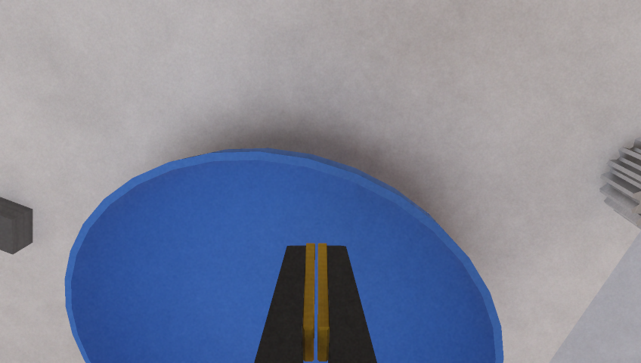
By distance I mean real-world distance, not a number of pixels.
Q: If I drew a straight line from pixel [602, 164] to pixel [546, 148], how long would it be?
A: around 0.026 m
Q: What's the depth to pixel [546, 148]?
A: around 0.158 m
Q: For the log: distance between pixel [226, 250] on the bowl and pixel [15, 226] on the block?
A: around 0.127 m
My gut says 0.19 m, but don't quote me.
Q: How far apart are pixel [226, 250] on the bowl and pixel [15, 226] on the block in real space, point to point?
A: around 0.127 m
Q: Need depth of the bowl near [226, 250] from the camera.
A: around 0.199 m
